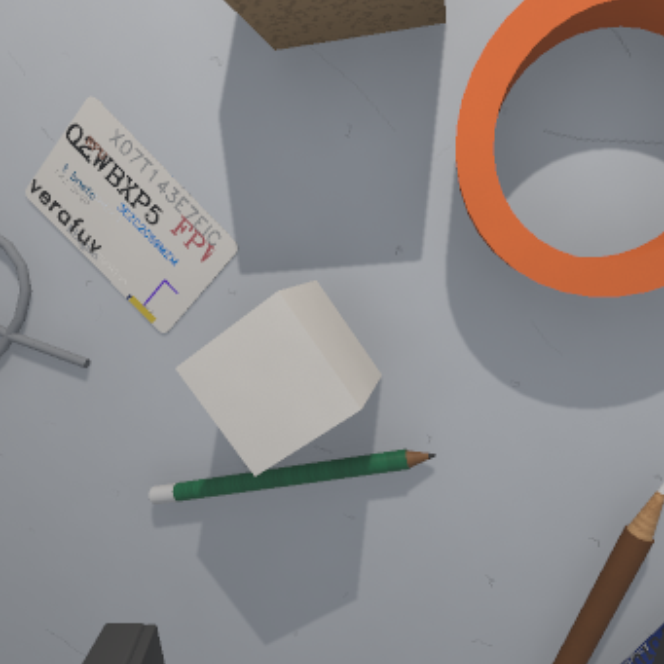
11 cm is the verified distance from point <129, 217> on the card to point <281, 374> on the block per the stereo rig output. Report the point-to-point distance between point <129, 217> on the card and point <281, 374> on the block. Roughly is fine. 11 cm
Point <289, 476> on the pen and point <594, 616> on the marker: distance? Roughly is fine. 14 cm
